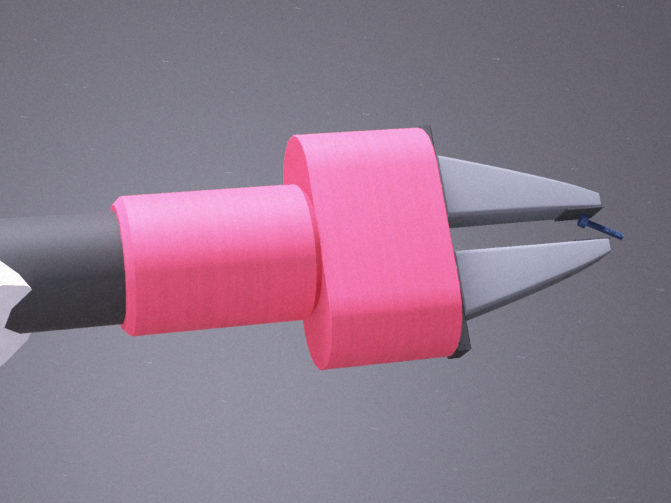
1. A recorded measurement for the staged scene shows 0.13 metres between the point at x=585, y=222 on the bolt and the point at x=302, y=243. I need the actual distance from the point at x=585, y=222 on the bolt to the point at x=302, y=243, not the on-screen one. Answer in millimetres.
In the real scene, the point at x=585, y=222 on the bolt and the point at x=302, y=243 are separated by 130mm, point to point.
